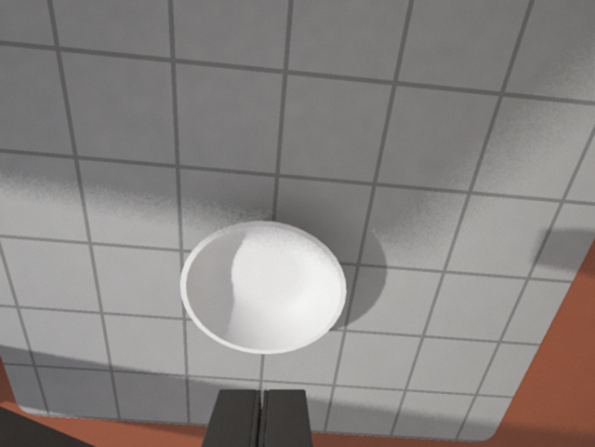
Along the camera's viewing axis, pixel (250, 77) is 7.8 inches out.
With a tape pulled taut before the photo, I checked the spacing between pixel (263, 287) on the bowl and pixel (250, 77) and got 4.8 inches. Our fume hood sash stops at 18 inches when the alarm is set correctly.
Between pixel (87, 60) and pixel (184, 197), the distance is 3.2 inches.
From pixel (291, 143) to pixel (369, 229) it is 2.7 inches.
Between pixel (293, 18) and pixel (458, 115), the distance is 3.7 inches.
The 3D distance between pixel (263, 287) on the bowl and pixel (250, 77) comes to 4.8 inches.
